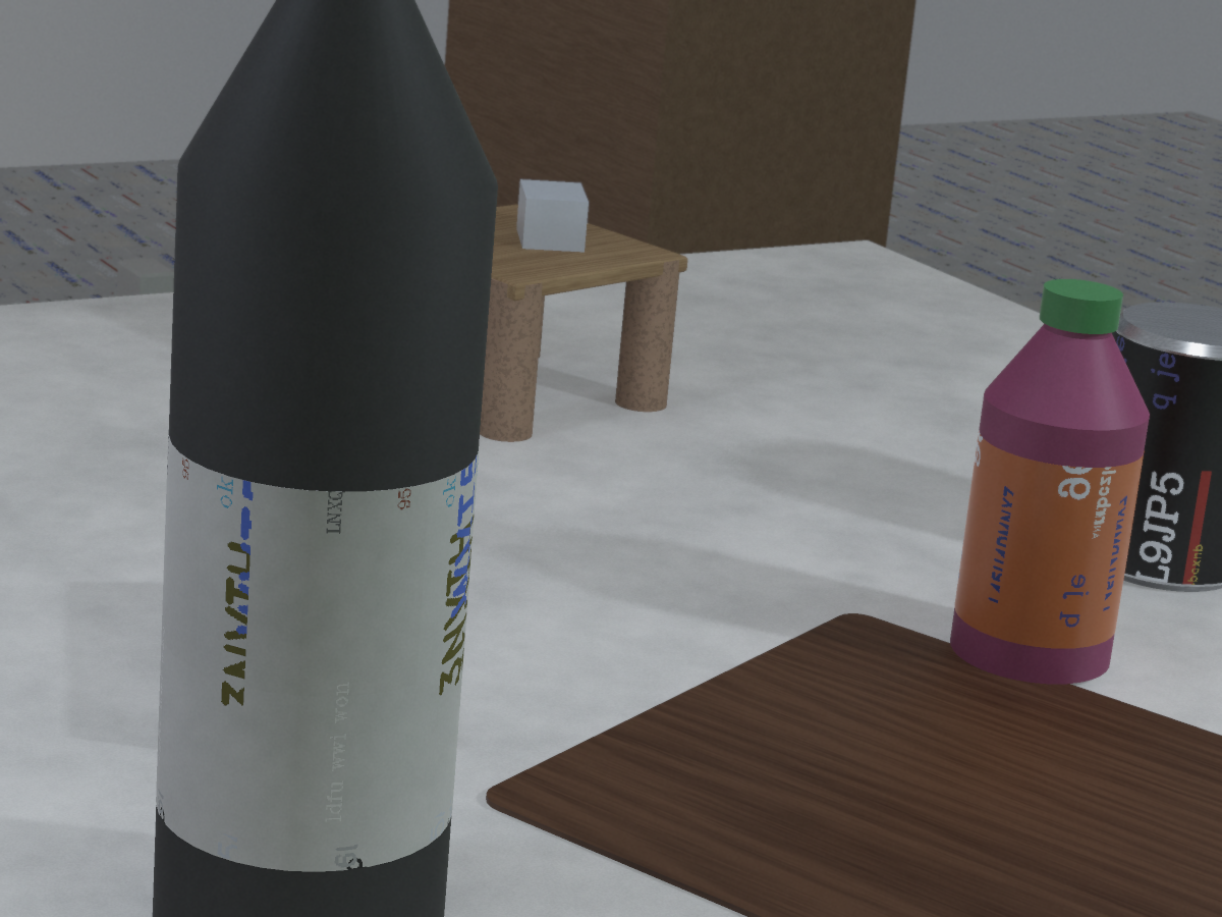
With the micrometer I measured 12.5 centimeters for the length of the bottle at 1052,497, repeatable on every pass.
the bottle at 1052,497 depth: 80.7 centimeters
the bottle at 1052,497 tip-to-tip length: 12.5 centimeters
